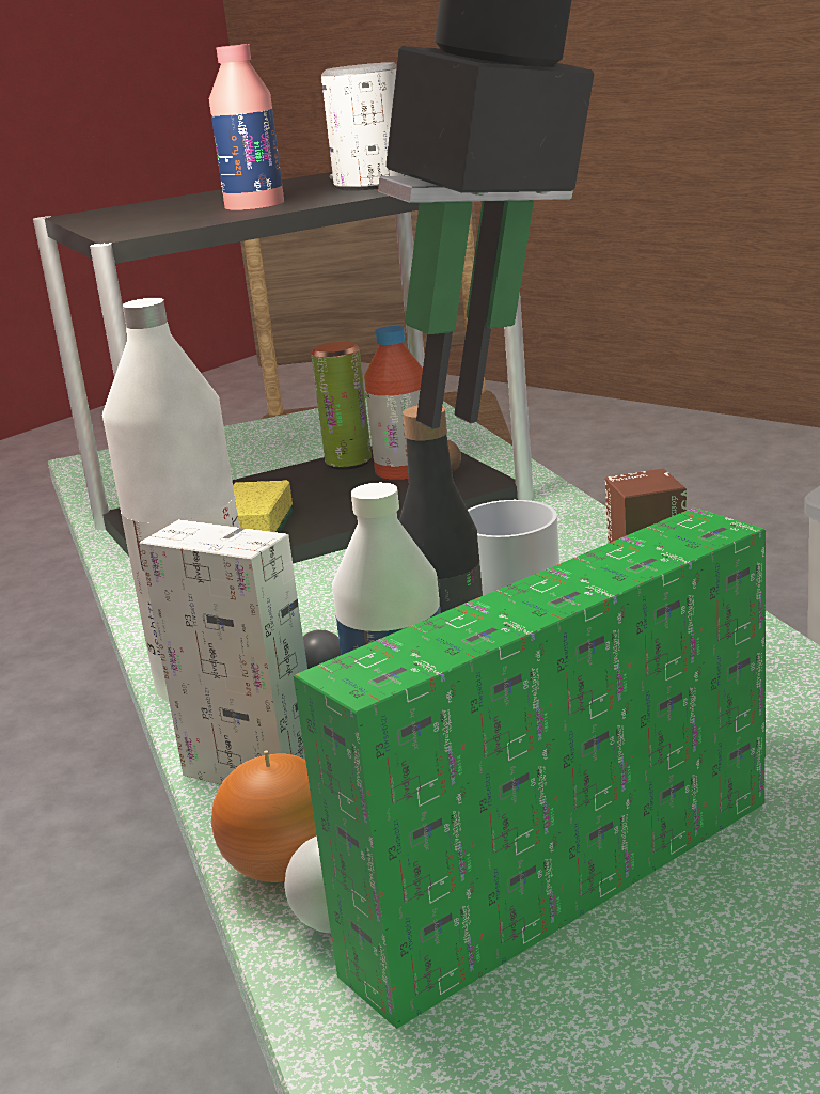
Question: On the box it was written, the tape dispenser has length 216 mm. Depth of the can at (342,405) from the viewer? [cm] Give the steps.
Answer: Physical size ≈ 13.9 cm
Edge pixels: (334, 342), (349, 468)
Size in pixels = √((349 - 334)² + (468 - 342)²) = 127 px
Focal length ≈ 1360 px
Distance = focal length · physical size / size in pixels = 1360 · 13.9 / 127 = 148.9 cm
